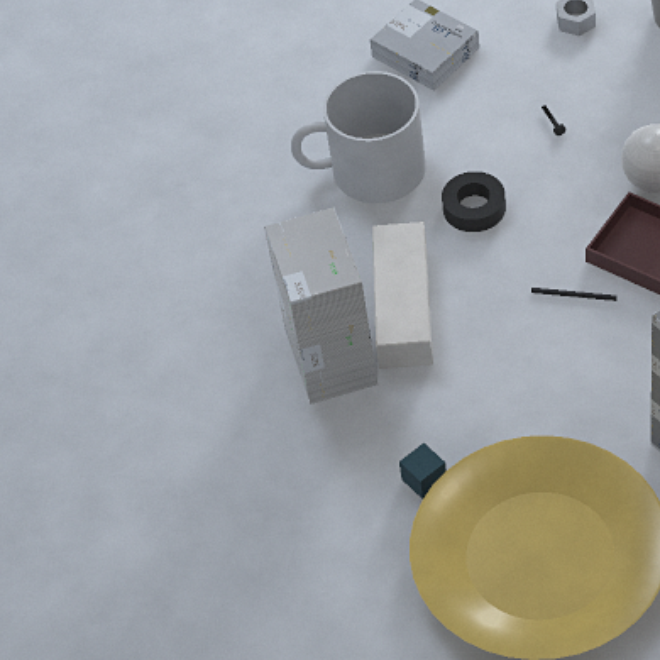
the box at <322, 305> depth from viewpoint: 6.1ft
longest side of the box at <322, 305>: 0.6ft
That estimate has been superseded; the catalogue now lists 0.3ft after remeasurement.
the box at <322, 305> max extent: 0.3ft
